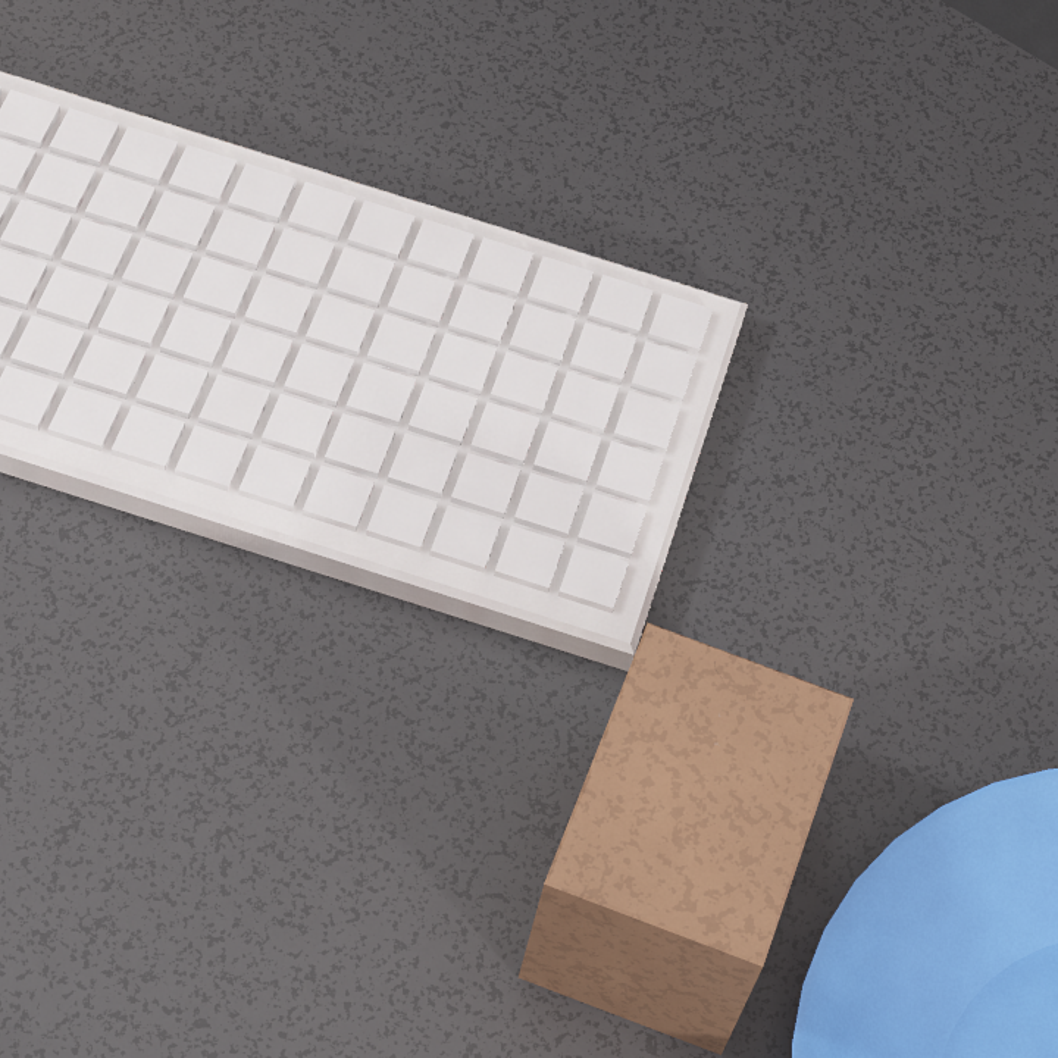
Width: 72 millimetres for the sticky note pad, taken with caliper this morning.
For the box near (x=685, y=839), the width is 57 millimetres.
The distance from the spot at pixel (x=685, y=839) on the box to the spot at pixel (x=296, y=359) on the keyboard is 204 millimetres.
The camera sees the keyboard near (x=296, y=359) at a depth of 788 millimetres.
